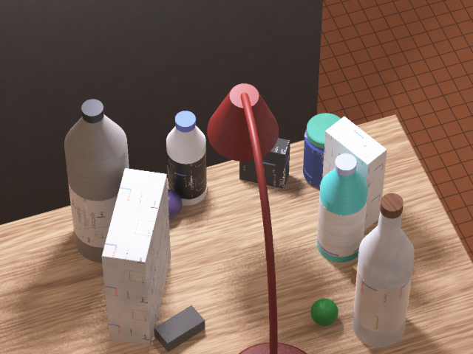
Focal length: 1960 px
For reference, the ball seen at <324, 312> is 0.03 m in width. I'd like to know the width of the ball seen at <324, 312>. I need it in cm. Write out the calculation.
Physical span = 3.0 cm (from the question)
There's nothing to calculate: the width is 3.0 cm.
